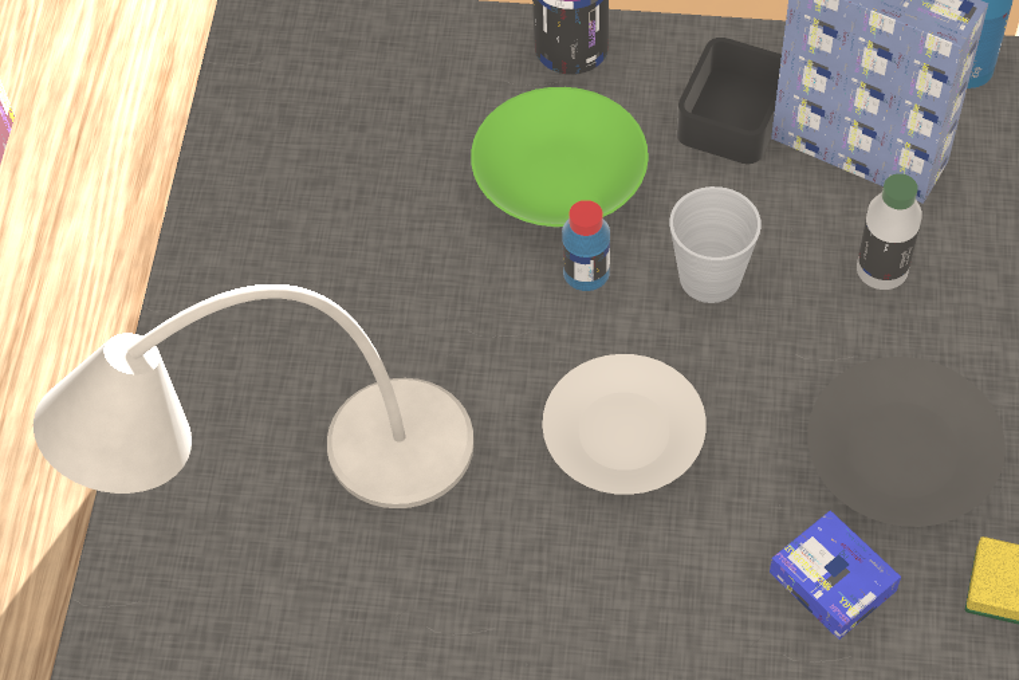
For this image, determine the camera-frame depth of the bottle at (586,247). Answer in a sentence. Seen from the camera, the bottle at (586,247) lies at a depth of 1.7 m.
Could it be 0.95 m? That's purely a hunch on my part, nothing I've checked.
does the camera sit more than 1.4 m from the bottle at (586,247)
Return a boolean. True
